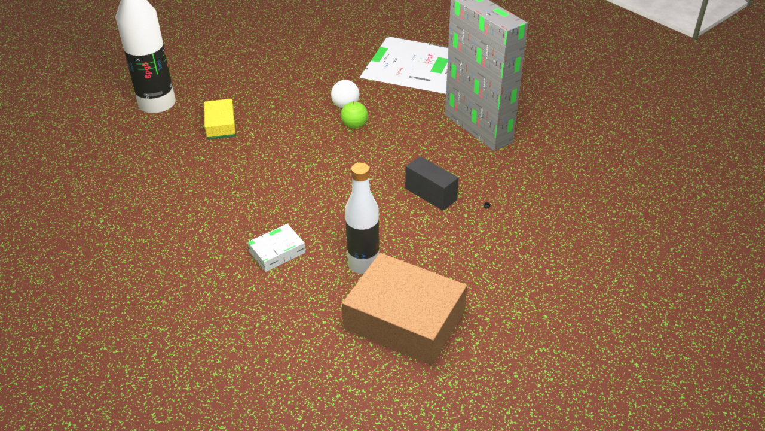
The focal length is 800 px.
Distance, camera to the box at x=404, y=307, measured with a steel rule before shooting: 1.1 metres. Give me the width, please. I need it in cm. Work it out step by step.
Distance = 110.0 cm, as given
Edges: (355, 286), (454, 327)
Span in the image = sqrt((454 - 355)^2 + (327 - 286)^2) = 107 px
Physical span = distance * span in the image / focal length = 110.0 * 107 / 800 = 14.7 cm
